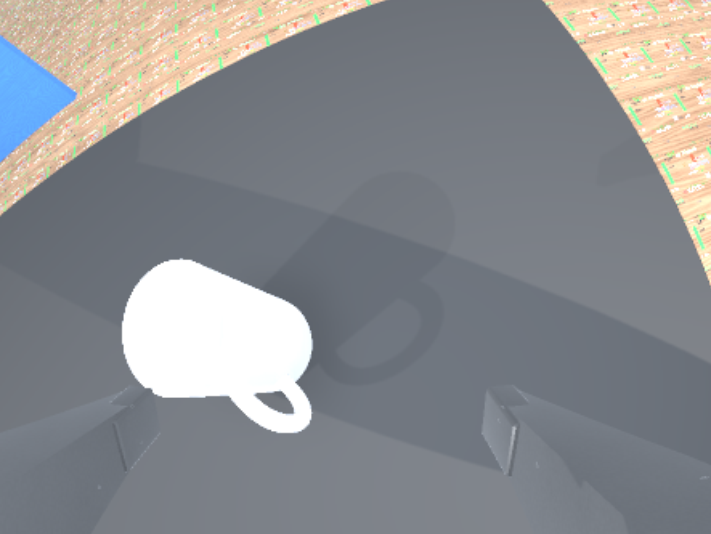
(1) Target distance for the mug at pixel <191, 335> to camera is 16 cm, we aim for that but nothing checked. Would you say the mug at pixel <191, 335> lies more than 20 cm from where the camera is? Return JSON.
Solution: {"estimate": true}
